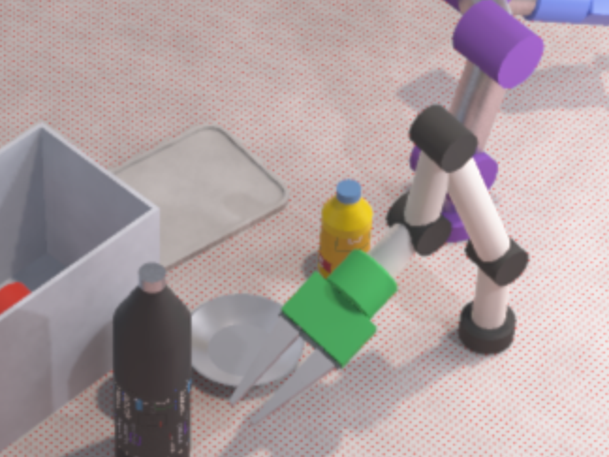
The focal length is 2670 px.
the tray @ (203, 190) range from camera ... 3.4 meters
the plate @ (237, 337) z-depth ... 3.2 meters
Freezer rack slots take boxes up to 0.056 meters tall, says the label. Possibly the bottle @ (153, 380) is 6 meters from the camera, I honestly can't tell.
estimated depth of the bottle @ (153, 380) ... 2.9 meters
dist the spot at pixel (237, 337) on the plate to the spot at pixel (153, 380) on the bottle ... 0.3 meters
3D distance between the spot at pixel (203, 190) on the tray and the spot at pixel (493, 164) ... 0.4 meters
